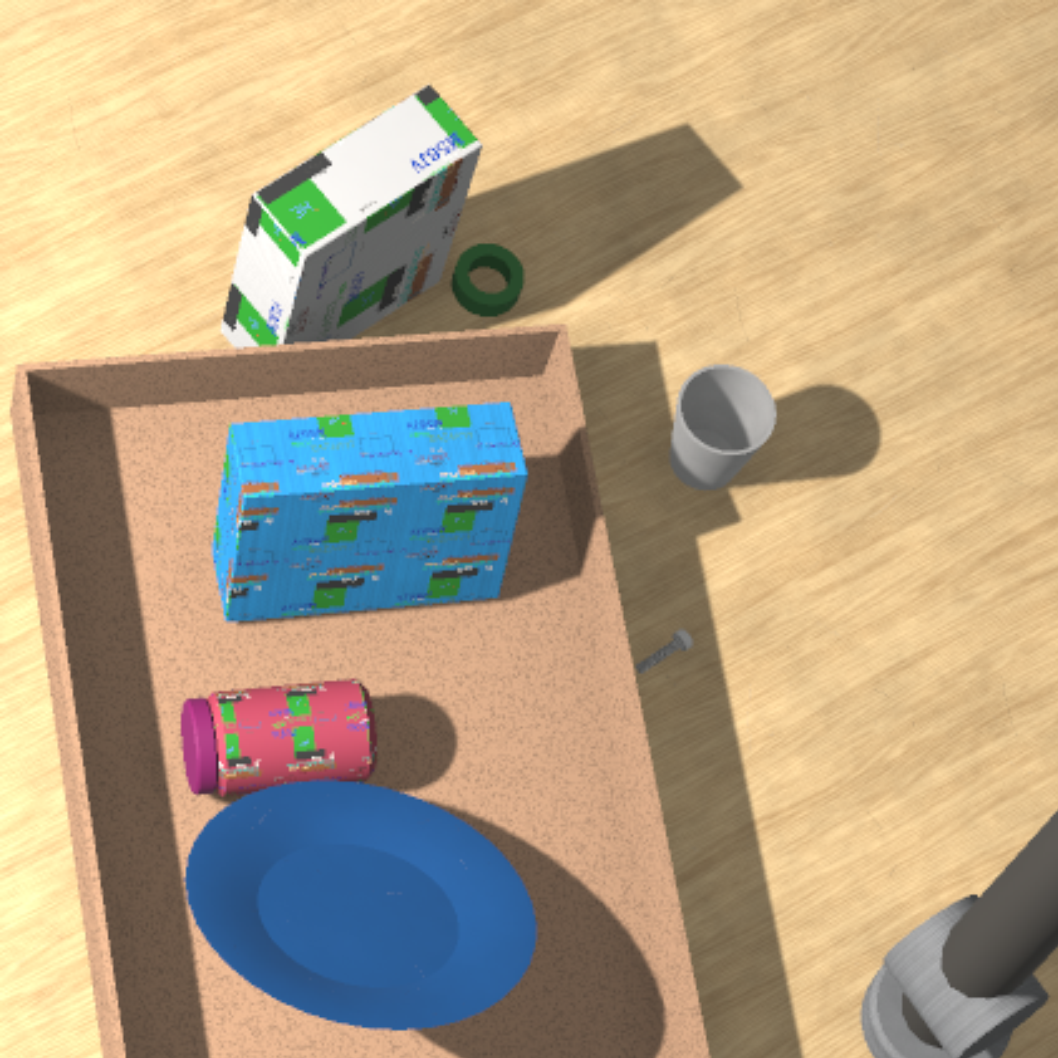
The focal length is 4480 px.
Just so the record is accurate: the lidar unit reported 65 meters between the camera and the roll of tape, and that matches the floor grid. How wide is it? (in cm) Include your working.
65 meters can't be right, so I'll go by the picture.
Depth ~ 334.6 cm
Opposite edges: (453, 280), (523, 280)
Size in pixels = 523 - 453 = 70 px
Actual size = depth * size in pixels / focal length = 334.6 * 70 / 4480 = 5.2 cm
